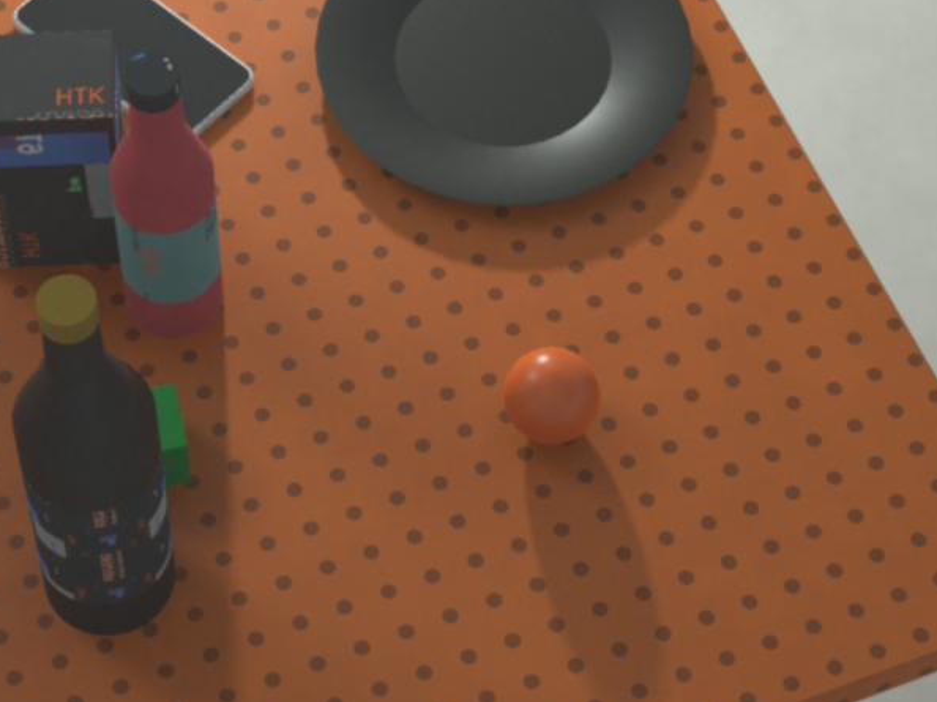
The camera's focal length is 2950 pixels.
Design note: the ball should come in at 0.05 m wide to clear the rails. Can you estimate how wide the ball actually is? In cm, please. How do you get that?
Distance from the camera ≈ 171.4 cm
Edge pixels: (518, 362), (586, 430)
Size in the image = √((586 - 518)² + (430 - 362)²) = 96 px
Actual size = distance from the camera × size in the image / focal length = 171.4 × 96 / 2950 = 5.6 cm
